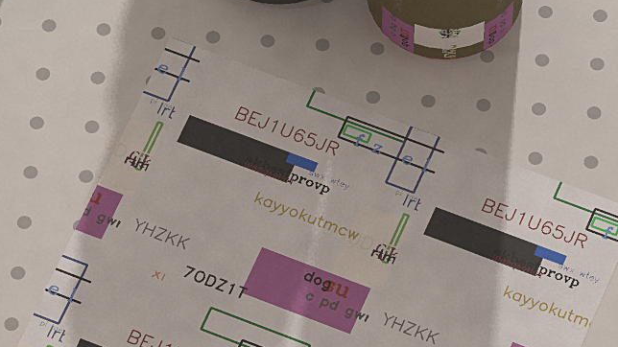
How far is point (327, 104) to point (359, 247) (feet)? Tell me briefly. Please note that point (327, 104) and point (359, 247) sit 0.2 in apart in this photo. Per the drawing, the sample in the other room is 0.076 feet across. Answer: Roughly 0.2 feet. The 0.2 in figure must have the wrong number or unit.
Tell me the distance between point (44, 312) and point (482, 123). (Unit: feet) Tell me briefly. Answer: I get 0.7 feet.
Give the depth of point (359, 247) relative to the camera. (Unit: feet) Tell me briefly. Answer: 6.1 feet or so.
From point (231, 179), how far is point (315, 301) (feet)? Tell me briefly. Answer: Roughly 0.2 feet in a straight line.
